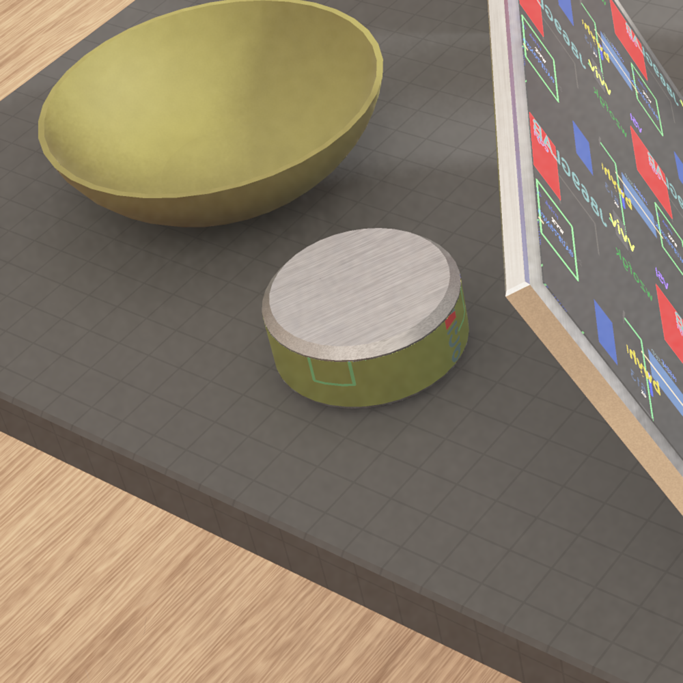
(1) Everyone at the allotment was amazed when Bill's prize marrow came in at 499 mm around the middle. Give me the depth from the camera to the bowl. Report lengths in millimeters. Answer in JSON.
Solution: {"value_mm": 927}
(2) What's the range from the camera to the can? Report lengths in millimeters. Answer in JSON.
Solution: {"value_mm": 735}
